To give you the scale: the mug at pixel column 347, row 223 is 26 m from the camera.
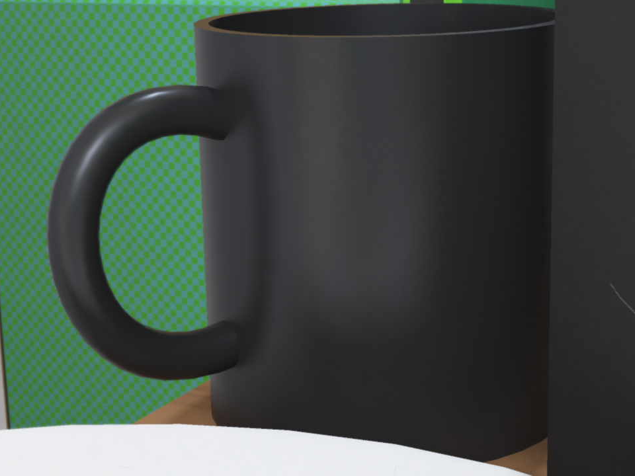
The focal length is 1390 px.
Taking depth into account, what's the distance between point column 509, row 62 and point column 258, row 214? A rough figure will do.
Roughly 6 cm in a straight line.
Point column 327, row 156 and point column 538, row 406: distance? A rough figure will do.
Looks like 7 cm.
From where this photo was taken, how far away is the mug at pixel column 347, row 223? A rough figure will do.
26 m can't be right. It looks like about 26 cm.
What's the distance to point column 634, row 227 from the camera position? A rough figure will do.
About 22 cm from the camera.
